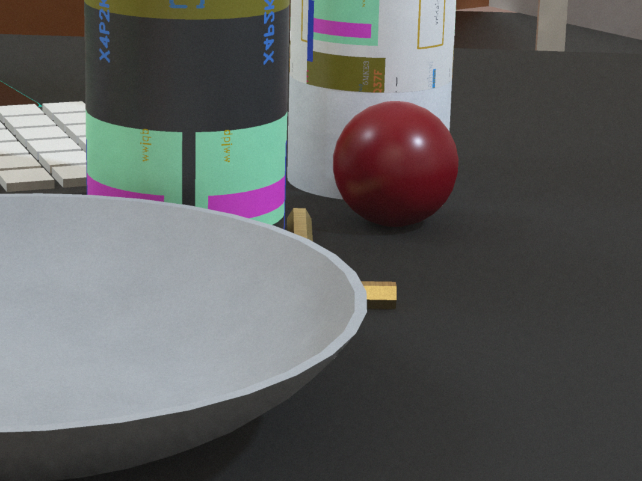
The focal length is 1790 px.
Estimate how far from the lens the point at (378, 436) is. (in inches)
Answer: approximately 17.4 inches
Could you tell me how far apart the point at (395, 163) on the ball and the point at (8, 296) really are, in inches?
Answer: approximately 5.8 inches
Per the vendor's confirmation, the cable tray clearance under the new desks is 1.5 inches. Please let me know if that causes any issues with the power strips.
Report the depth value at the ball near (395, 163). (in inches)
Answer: approximately 23.2 inches
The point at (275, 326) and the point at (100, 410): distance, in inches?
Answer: approximately 2.1 inches
